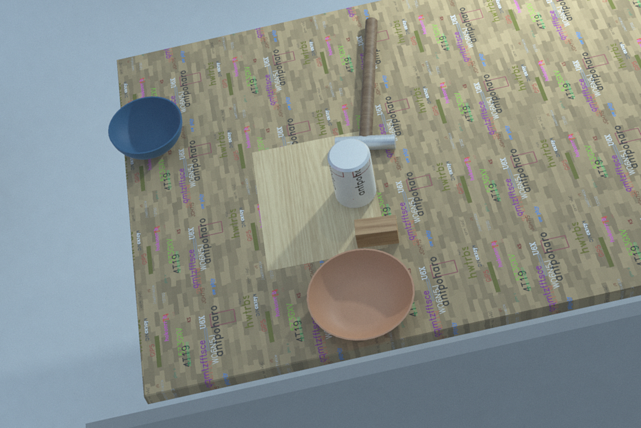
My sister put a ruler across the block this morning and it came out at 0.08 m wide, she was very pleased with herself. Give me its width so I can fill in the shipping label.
0.08 m.
